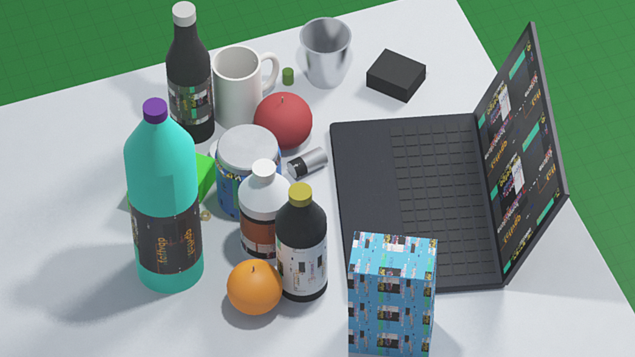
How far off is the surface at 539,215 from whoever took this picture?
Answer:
9.5ft.
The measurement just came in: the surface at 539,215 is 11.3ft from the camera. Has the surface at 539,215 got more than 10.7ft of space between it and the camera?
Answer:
Yes.
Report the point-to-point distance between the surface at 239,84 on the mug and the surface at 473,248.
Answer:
1.5ft.
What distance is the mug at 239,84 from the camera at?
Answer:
12ft.
